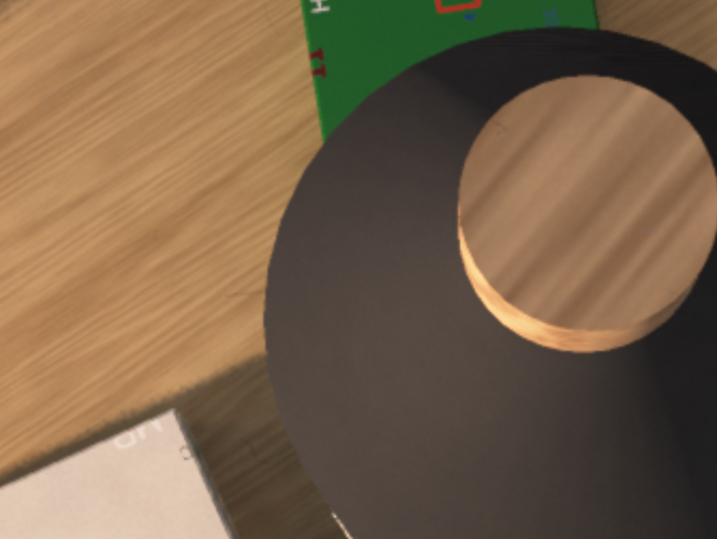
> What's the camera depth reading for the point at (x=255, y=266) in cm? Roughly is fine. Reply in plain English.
About 59 cm from the camera.
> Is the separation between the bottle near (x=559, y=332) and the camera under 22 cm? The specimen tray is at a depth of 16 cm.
Nope.
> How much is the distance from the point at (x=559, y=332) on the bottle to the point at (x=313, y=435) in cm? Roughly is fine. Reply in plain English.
~8 cm
